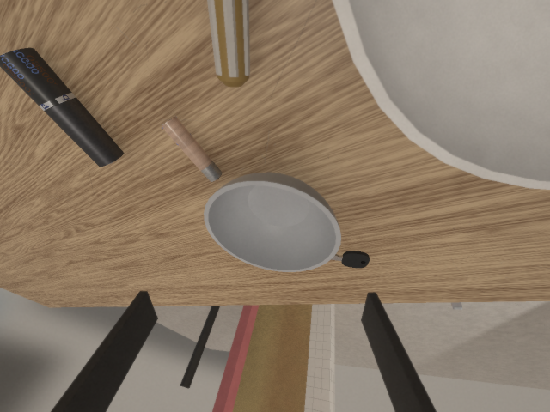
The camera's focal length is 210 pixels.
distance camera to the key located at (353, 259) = 0.187 meters
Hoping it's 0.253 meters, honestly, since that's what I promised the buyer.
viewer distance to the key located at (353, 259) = 0.187 meters
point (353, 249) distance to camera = 0.182 meters
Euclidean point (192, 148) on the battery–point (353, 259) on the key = 0.156 meters
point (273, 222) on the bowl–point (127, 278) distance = 0.317 meters
